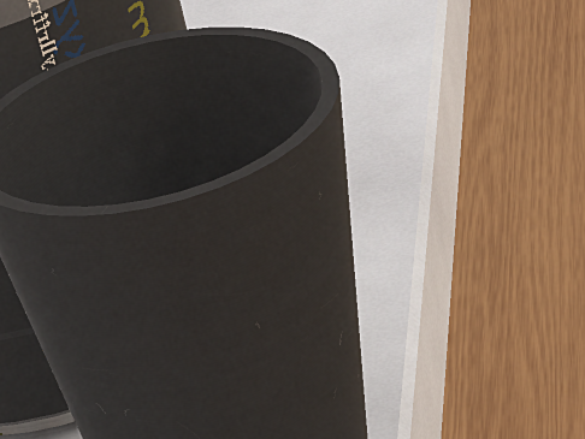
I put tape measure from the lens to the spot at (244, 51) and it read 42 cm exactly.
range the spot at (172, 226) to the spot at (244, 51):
5.1 cm
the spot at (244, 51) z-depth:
42 cm
